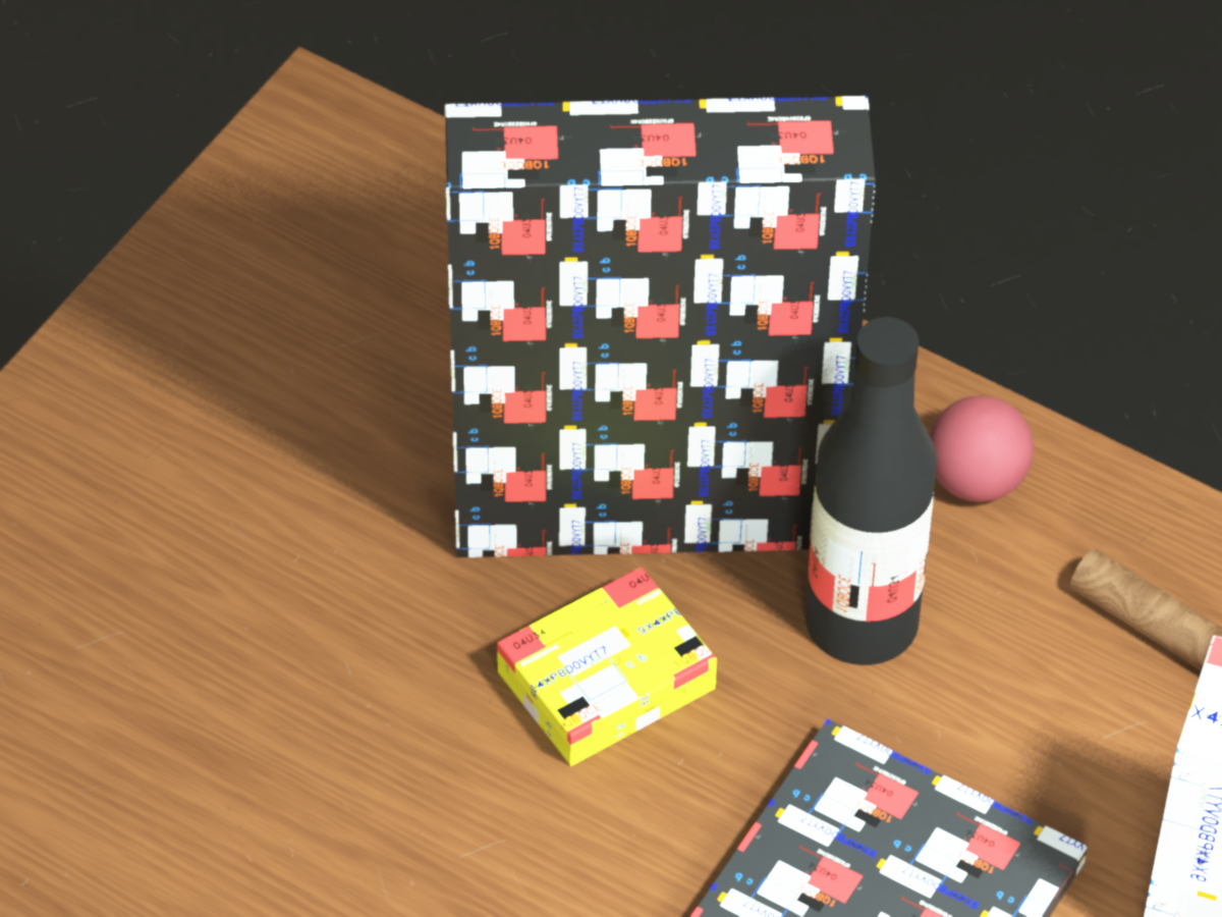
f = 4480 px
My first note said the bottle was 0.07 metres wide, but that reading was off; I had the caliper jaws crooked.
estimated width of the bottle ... 0.06 metres
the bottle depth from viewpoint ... 2.23 metres
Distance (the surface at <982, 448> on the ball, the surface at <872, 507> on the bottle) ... 0.15 metres
